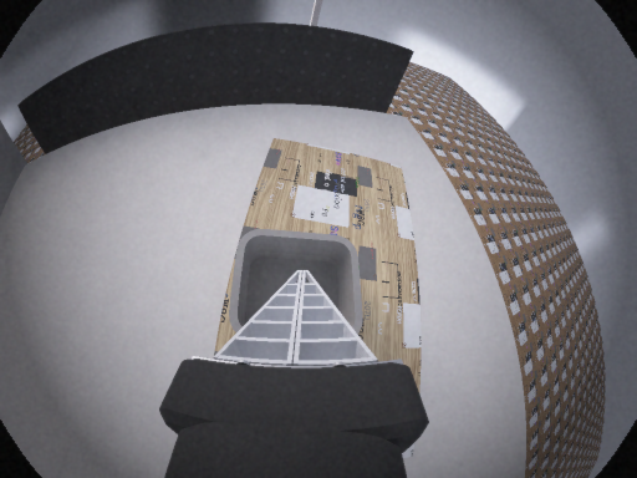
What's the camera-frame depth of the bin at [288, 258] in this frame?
0.261 m
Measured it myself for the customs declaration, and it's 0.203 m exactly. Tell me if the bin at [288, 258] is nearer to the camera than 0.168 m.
no
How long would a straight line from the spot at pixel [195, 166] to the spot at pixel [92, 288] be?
0.186 m
